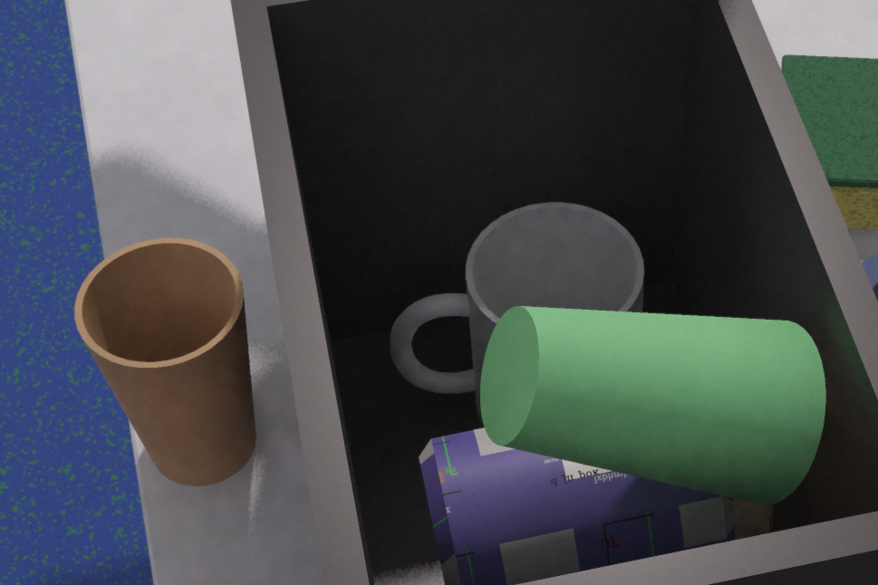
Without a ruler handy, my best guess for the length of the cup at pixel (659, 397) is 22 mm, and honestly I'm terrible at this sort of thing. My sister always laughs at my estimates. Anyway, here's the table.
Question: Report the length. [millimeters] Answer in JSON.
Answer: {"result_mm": 119}

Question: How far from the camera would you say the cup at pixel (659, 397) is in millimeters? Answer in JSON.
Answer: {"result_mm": 588}

